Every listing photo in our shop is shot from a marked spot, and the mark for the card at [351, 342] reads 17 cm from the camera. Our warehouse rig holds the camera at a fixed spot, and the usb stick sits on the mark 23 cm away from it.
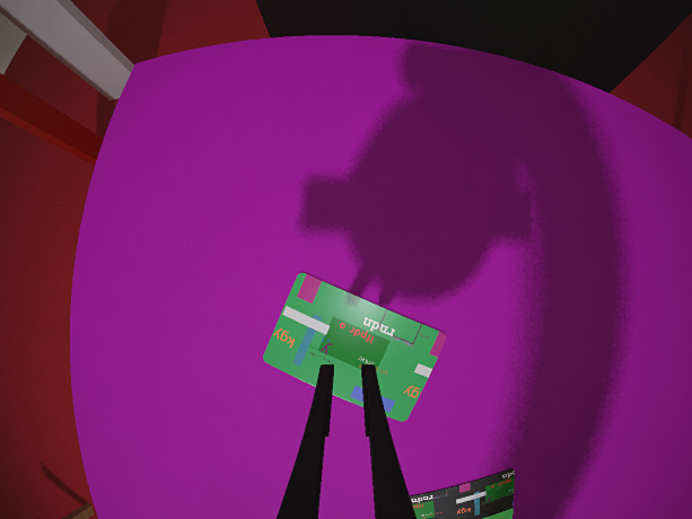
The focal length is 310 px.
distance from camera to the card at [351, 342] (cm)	17
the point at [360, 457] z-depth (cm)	16
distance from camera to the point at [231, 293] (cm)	18
